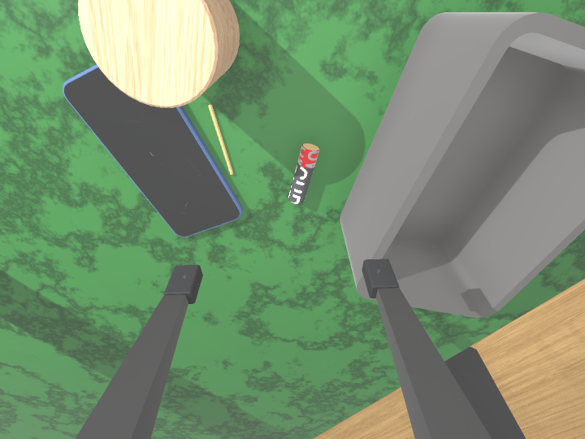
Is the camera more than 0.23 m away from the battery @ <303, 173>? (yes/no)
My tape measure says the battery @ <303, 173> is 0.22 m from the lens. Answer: No.
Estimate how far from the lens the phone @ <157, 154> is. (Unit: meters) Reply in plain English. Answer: It's 0.22 m away.
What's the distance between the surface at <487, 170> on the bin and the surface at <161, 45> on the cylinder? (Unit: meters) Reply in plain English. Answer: It comes to 0.24 m.
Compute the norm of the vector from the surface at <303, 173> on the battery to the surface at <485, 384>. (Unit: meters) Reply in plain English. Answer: It comes to 1.8 m.
